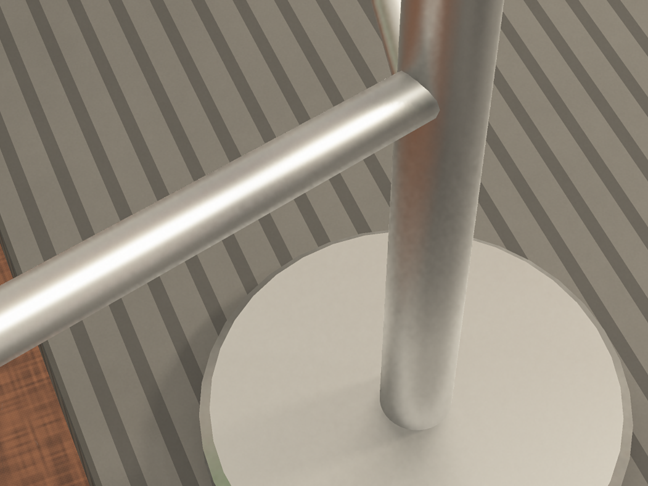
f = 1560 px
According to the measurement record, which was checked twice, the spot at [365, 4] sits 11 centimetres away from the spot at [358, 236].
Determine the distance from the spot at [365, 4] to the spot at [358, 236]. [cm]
11 centimetres.
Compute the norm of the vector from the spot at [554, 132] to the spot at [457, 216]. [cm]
Approx. 16.7 centimetres.
